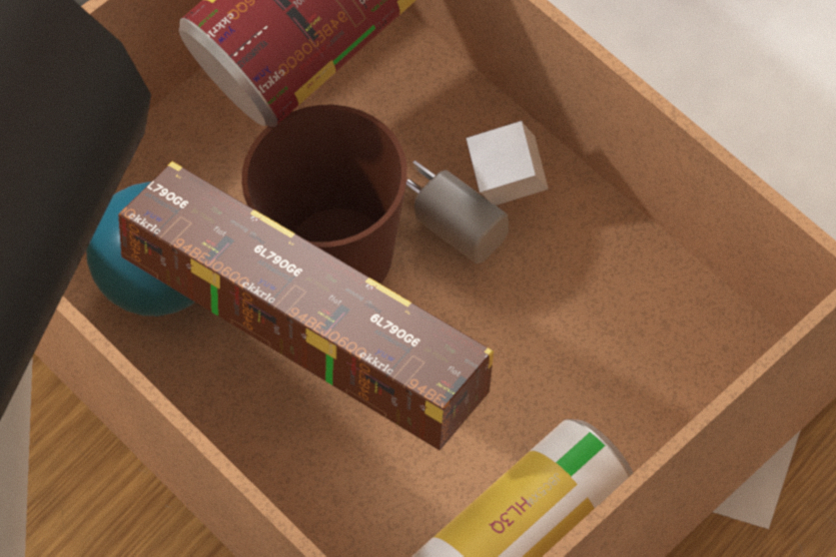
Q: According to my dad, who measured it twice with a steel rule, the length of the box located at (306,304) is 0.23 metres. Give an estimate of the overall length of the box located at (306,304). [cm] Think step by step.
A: True span: about 23.0 cm (from the question)
No estimate is needed, so the answer is 23.0 cm.
